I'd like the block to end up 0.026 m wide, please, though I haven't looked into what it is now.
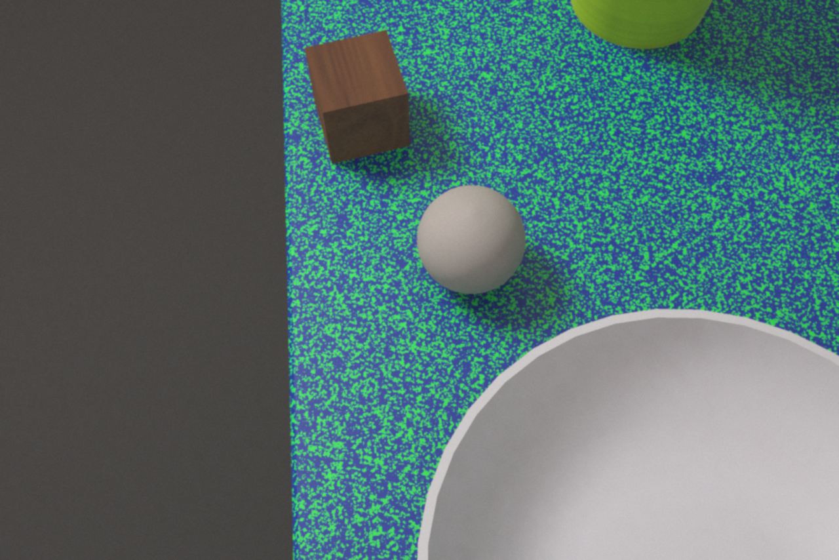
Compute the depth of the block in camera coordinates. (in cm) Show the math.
True size ≈ 3.5 cm
Endpoints: (316, 106), (405, 85)
Size in pixels = √((405 - 316)² + (106 - 85)²) = 91 px
Focal length ≈ 880 px
Depth = focal length · true size / size in pixels = 880 · 3.5 / 91 = 33.8 cm
